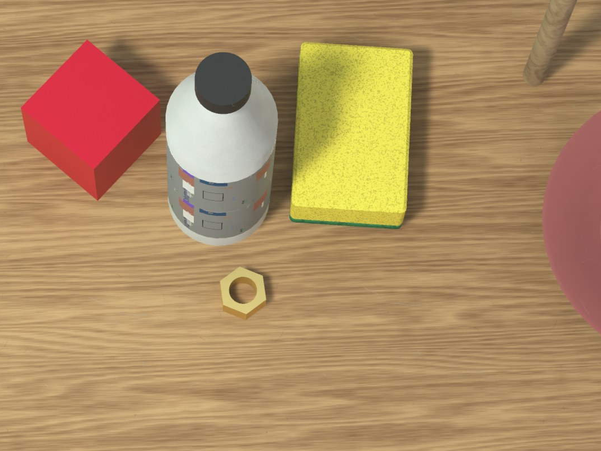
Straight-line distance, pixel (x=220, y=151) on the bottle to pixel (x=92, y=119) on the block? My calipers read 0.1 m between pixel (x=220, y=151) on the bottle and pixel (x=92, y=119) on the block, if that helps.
0.1 m

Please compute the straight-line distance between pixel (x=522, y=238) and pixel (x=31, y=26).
0.26 m

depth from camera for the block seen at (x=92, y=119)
1.01 m

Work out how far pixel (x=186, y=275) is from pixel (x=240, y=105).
0.15 m

